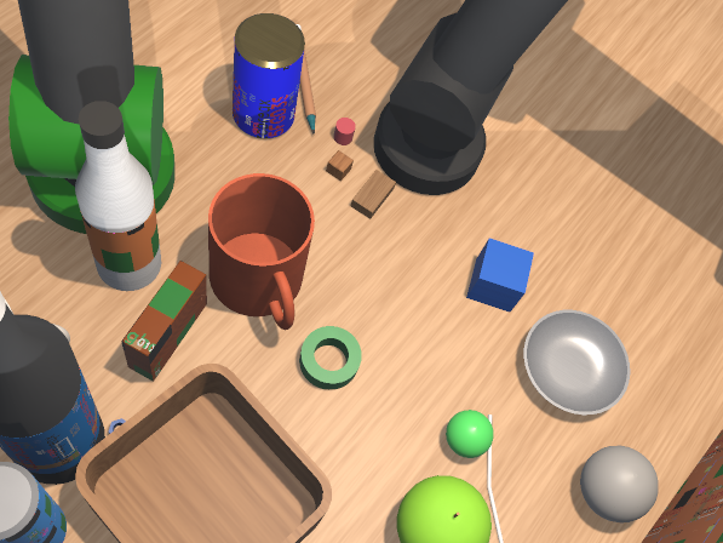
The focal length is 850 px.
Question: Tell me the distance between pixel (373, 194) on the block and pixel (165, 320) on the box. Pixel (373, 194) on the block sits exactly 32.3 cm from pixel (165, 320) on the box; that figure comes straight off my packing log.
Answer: 32.3 cm

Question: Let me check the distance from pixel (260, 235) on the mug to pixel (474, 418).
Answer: 33.8 cm

